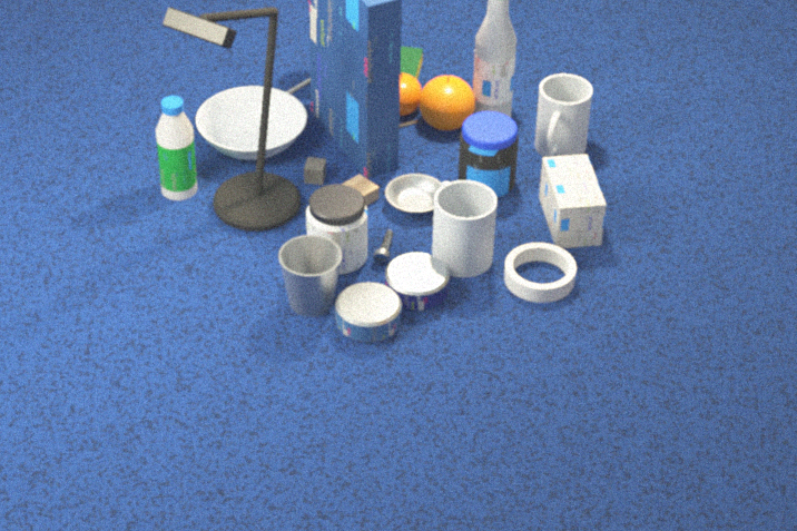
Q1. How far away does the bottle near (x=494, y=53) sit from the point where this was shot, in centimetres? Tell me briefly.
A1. The distance from the camera to the bottle near (x=494, y=53) is 242 cm.

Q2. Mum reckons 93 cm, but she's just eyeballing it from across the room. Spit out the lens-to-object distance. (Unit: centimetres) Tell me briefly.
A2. The distance from the camera to the bottle near (x=494, y=53) is 242 cm.

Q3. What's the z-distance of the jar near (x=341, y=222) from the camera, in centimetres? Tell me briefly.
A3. Measured from the camera, the jar near (x=341, y=222) is 219 cm away.

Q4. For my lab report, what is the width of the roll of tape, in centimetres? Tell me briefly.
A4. The physical width of the roll of tape comes out to 9 cm.

